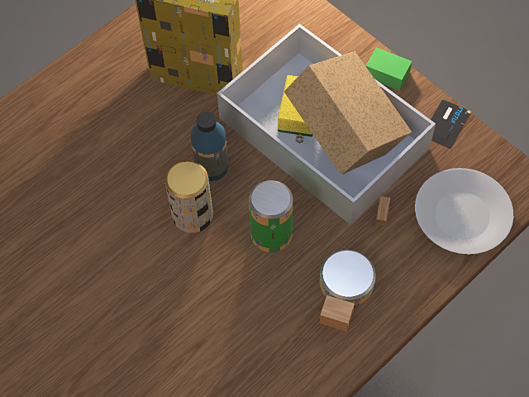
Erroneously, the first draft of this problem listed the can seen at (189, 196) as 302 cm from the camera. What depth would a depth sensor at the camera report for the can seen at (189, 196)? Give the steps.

Actual size ≈ 6.3 cm
Edge pixels: (169, 200), (210, 194)
Size in the image = √((210 - 169)² + (200 - 194)²) = 41 px
Focal length ≈ 960 px
Depth = focal length × actual size / size in the image = 960 × 6.3 / 41 = 147.5 cm
